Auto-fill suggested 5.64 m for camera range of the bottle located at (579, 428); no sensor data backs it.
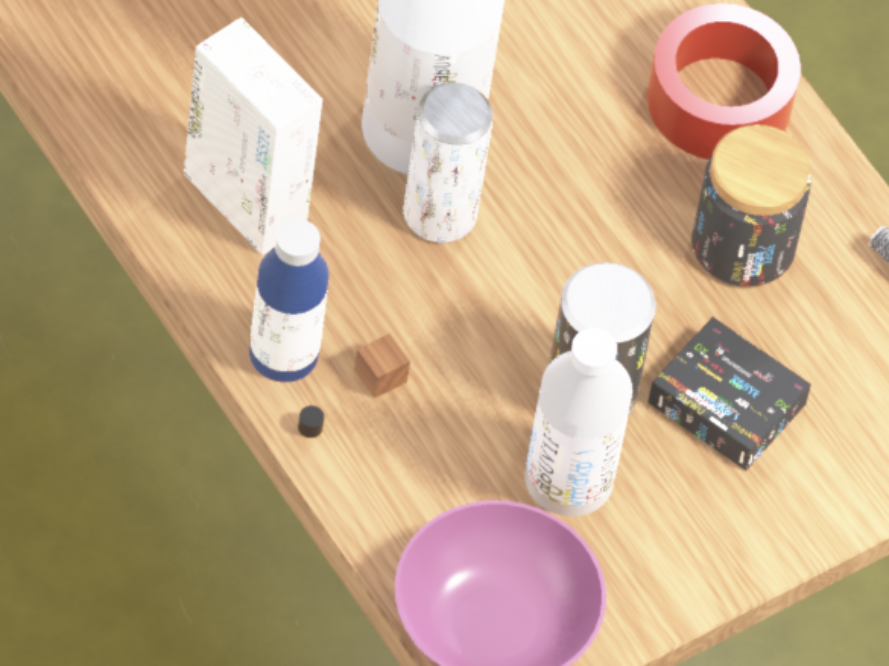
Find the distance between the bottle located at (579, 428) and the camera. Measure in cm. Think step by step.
Real size ≈ 6.1 cm
Edges: (537, 413), (623, 430)
Apparent size = √((623 - 537)² + (430 - 413)²) = 88 px
Focal length ≈ 6610 px
Depth = focal length × real size / apparent size = 6610 × 6.1 / 88 = 458.2 cm
